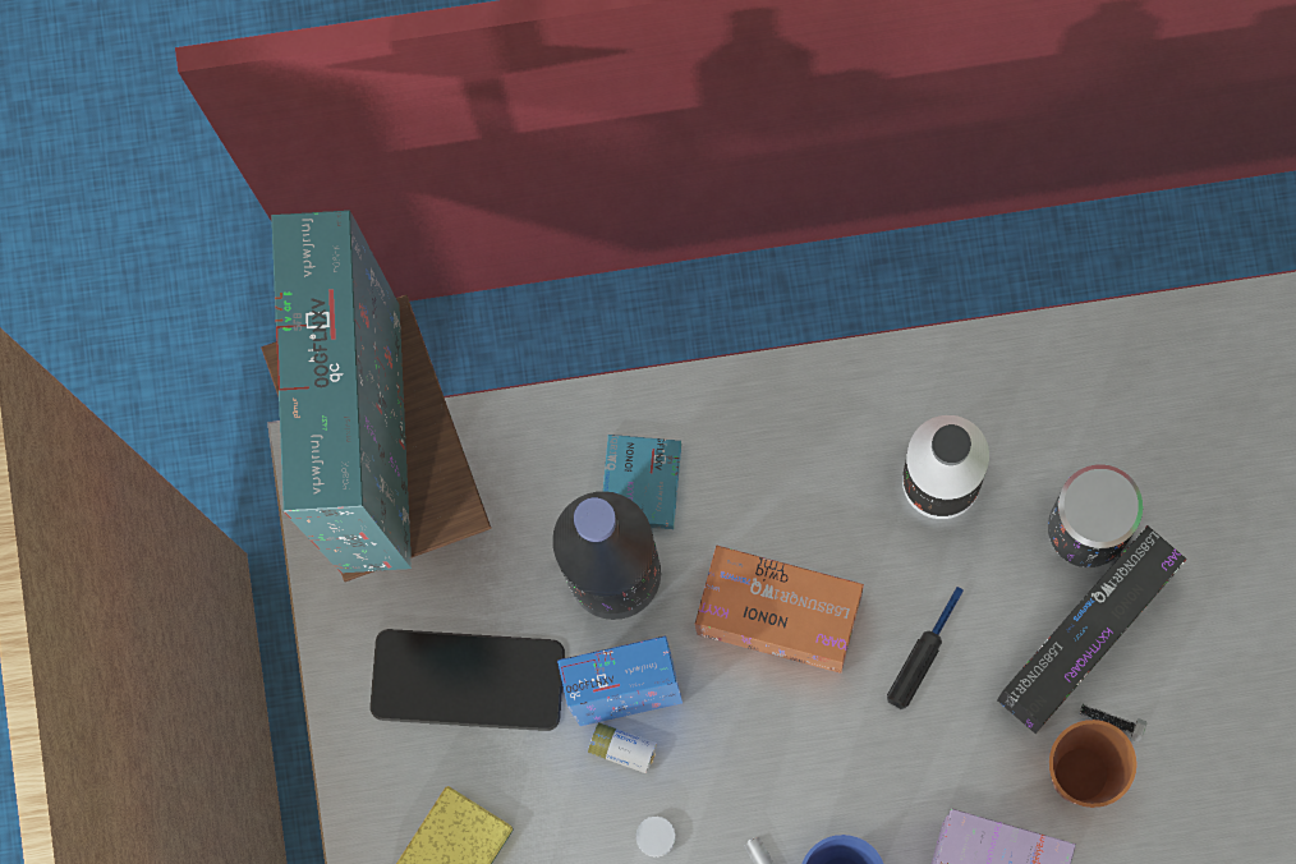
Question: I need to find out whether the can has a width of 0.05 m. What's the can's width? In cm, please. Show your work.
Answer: Depth ≈ 274.9 cm
Edges: (1060, 493), (1129, 539)
Apparent size = √((1129 - 1060)² + (539 - 493)²) = 83 px
Focal length ≈ 3530 px
True size = depth × apparent size / focal length = 274.9 × 83 / 3530 = 6.5 cm
